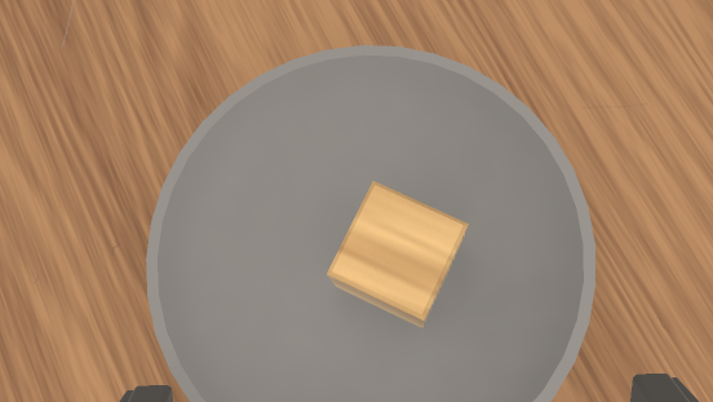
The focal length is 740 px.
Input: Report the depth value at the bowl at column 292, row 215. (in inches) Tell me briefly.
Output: Looks like 8.6 in.
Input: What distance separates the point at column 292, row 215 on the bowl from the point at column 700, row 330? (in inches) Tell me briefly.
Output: The distance is about 4.8 in.
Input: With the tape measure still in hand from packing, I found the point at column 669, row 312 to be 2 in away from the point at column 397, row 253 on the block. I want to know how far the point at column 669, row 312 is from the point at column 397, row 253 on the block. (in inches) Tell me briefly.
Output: It comes to 2 in.
